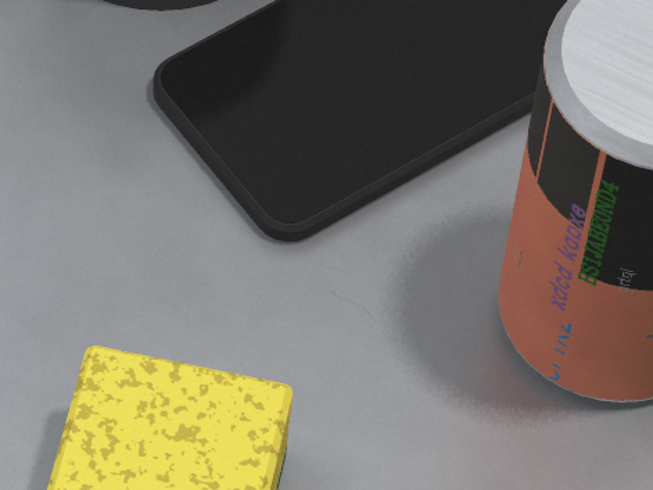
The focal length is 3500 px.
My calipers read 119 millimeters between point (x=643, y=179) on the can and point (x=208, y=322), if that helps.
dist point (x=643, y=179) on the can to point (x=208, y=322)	119 millimeters
